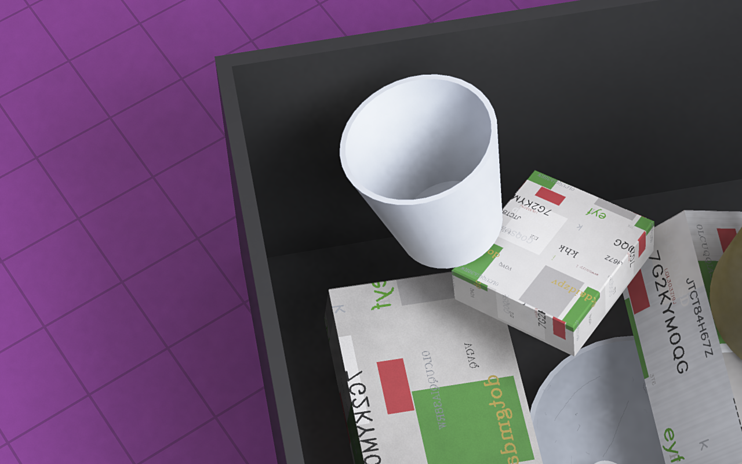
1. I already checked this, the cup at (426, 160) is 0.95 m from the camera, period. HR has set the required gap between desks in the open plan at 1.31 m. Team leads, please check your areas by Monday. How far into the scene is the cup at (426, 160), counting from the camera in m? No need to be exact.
0.95
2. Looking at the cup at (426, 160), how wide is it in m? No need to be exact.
0.08
